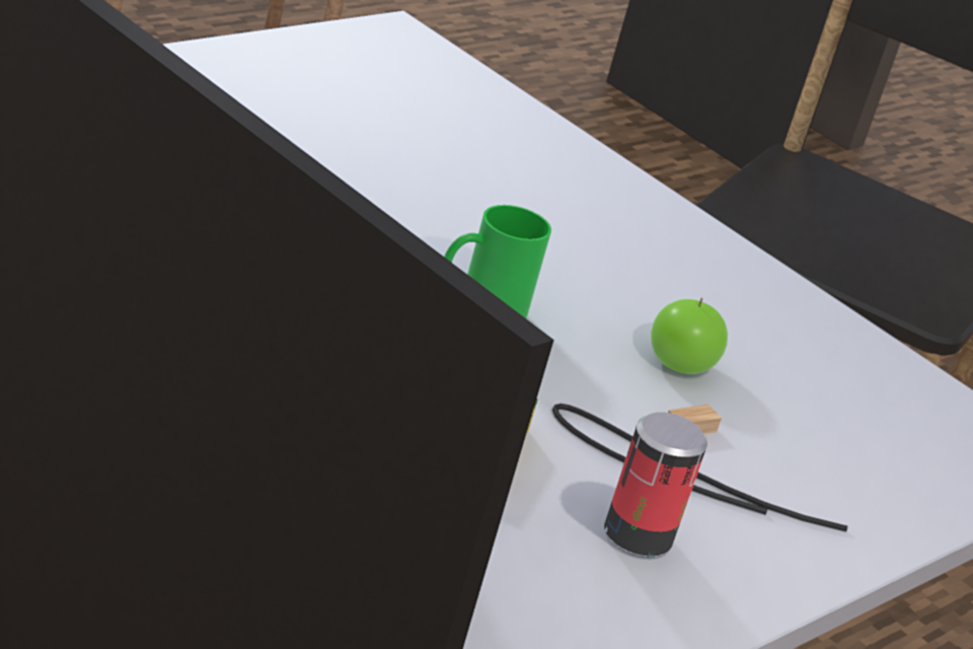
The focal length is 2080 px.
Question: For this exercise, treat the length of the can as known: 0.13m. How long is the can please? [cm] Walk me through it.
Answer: True span: about 13.0 cm (from the question)
Answer: 13.0 cm
